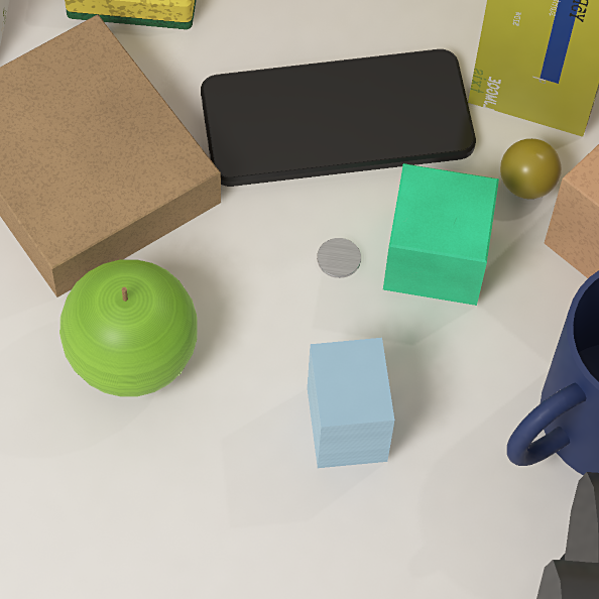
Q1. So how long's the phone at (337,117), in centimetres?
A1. 14.3 centimetres.

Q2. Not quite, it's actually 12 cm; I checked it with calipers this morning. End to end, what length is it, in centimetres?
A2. 12 centimetres.

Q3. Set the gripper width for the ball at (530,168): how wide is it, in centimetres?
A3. 2.6 centimetres.

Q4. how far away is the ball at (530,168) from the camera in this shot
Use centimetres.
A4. 84.2 centimetres.

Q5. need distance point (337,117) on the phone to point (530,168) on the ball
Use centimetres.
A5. 9.3 centimetres.

